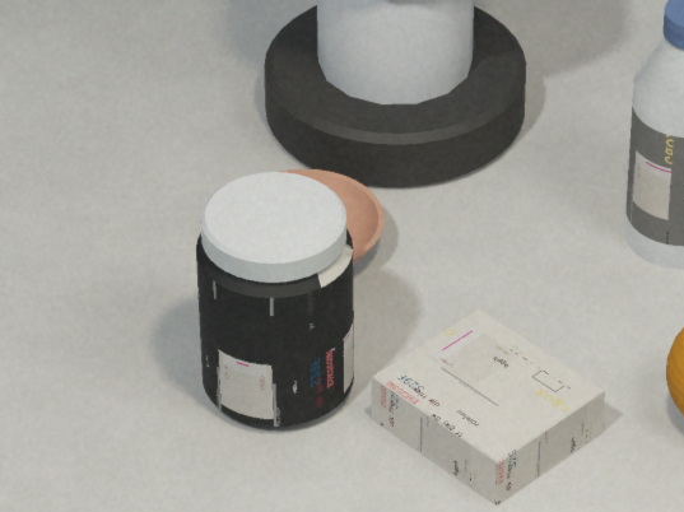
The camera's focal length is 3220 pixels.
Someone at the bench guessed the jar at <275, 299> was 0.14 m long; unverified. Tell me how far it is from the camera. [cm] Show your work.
Physical size: about 11.9 cm
Edges: (275, 172), (275, 426)
Size in pixels = 426 - 172 = 254 px
Distance = focal length * physical size / size in pixels = 3220 * 11.9 / 254 = 150.9 cm
